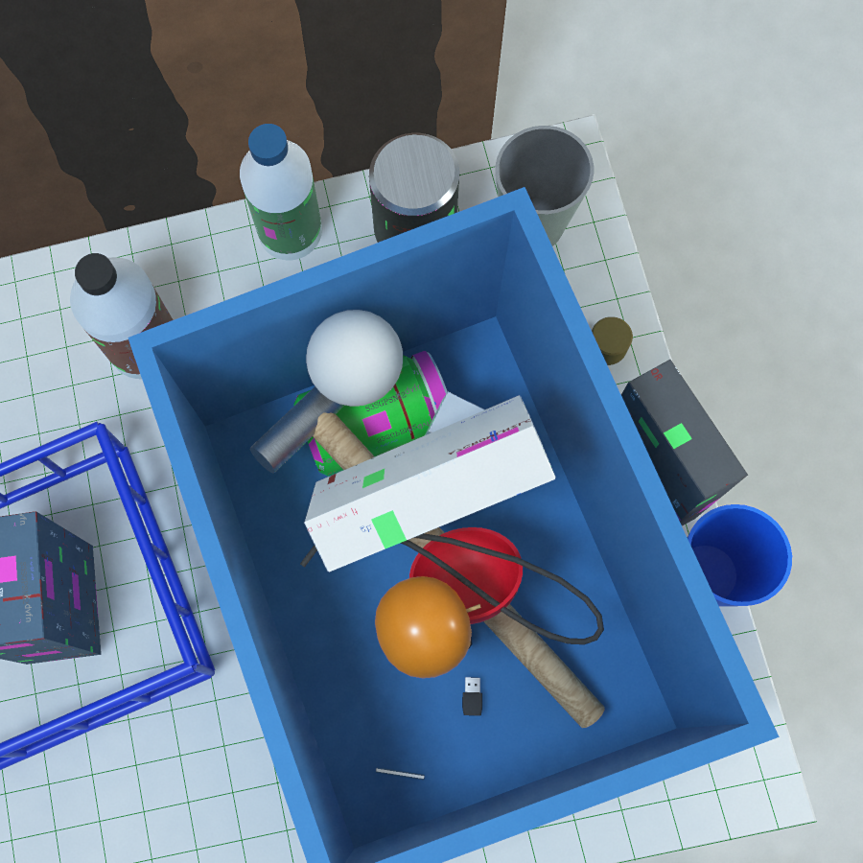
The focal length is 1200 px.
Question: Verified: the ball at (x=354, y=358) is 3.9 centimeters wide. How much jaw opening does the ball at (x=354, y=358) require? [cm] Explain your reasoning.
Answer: Actual size = 3.9 cm (your figure)
Answer: 3.9 cm
